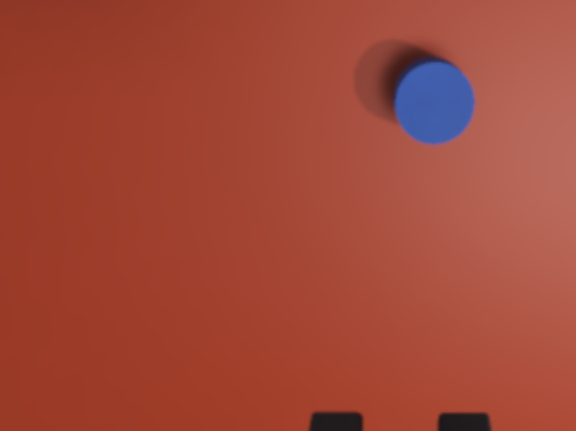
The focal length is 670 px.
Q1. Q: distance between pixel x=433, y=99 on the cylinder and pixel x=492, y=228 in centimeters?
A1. 9 cm

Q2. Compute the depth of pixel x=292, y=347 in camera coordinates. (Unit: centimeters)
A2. 42.3 cm

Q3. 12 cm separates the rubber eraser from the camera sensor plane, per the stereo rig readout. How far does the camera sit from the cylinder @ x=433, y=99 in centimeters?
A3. 34.2 cm

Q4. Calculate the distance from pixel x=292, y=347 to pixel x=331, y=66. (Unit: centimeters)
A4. 17.2 cm

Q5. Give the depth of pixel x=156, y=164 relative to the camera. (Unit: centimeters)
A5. 39.3 cm

